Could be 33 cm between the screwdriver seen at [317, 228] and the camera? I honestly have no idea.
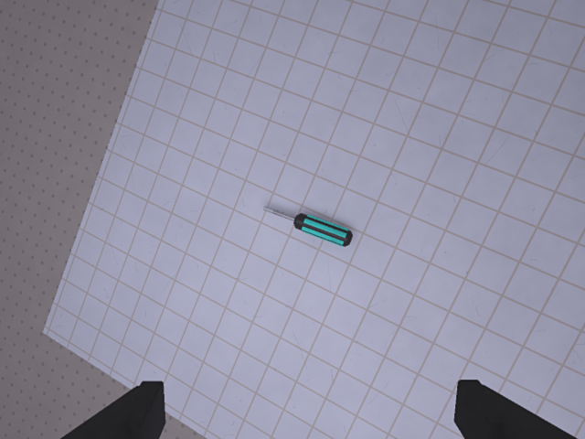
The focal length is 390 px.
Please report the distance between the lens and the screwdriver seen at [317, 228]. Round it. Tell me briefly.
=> Close to 35 cm.
